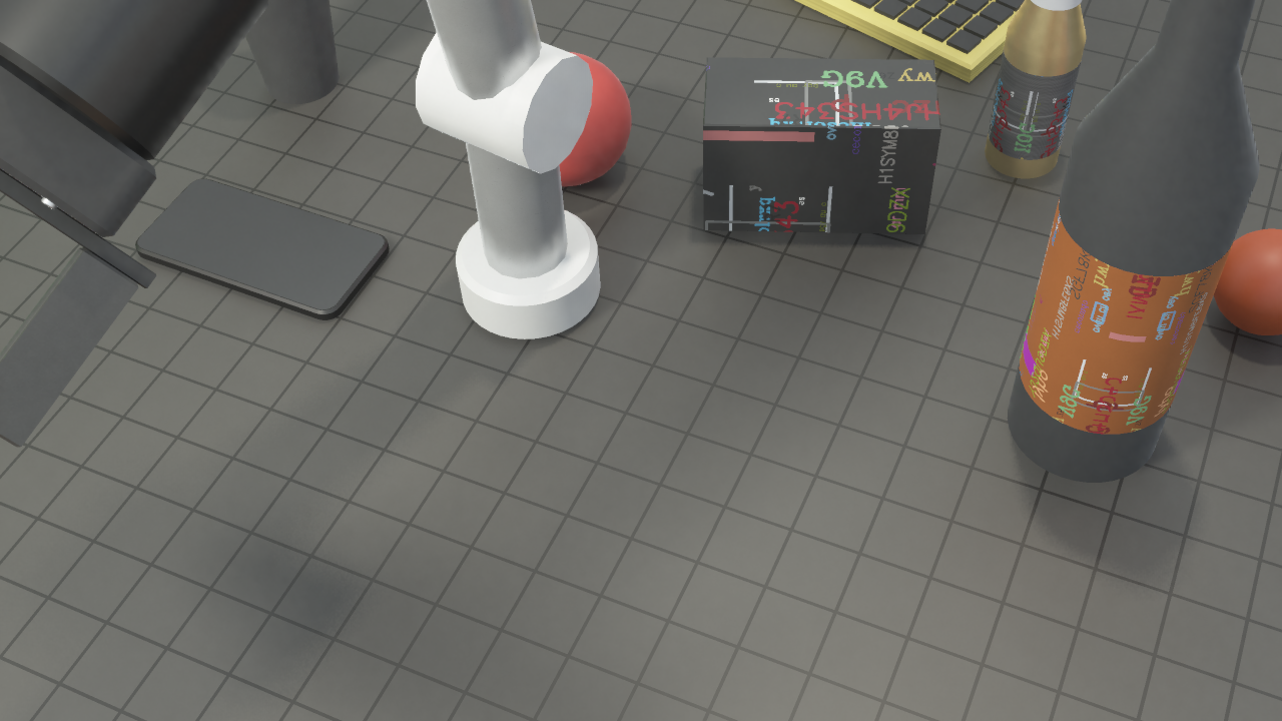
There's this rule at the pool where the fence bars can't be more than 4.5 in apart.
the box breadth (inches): 5
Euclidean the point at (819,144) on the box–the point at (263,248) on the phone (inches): 12.8
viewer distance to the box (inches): 31.9
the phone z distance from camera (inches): 33.8
